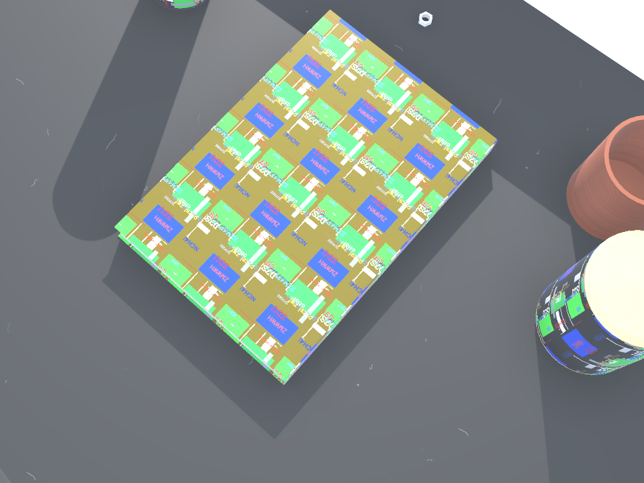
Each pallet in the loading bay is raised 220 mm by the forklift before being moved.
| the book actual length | 240 mm |
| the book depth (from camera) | 691 mm |
